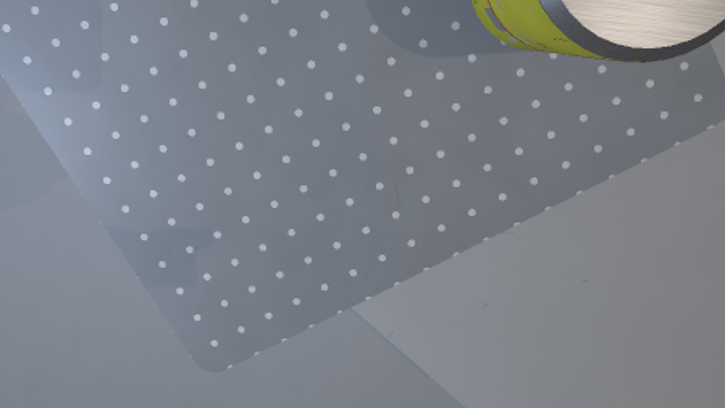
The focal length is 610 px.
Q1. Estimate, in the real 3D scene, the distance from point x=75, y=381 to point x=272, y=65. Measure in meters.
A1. around 1.122 m

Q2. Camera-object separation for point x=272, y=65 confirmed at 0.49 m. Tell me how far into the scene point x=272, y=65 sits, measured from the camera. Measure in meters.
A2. 0.49 m

